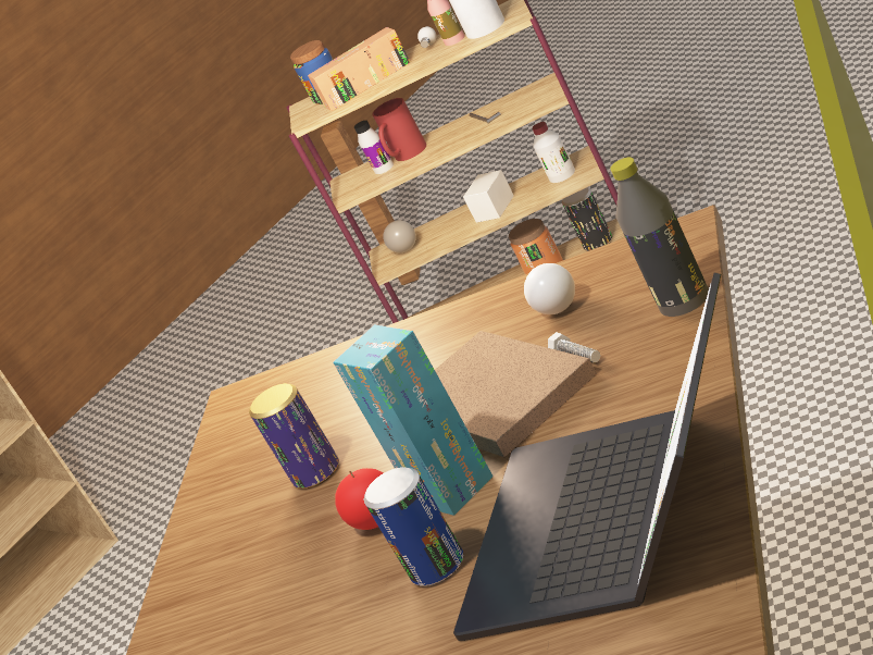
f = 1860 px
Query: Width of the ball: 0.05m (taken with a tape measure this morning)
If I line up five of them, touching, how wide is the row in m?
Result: 0.25
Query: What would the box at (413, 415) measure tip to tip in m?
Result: 0.18
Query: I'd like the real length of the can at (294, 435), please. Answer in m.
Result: 0.1
